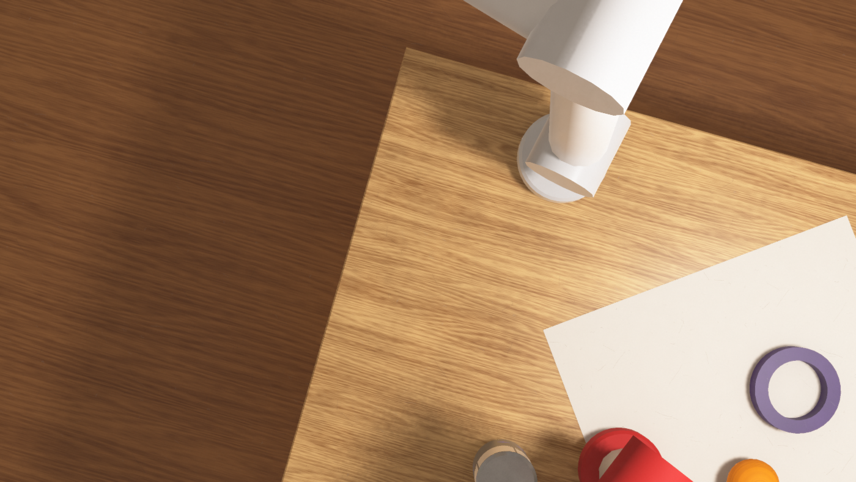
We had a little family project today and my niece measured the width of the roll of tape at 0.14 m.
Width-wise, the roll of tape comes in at 0.14 m.
